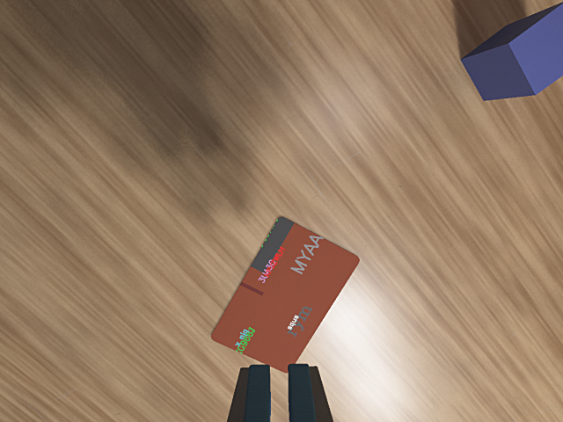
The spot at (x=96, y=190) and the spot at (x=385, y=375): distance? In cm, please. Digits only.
20.3
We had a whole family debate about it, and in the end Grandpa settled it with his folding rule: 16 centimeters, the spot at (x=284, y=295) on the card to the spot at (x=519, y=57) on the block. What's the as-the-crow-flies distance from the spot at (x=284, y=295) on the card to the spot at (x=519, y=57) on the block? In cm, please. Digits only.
16
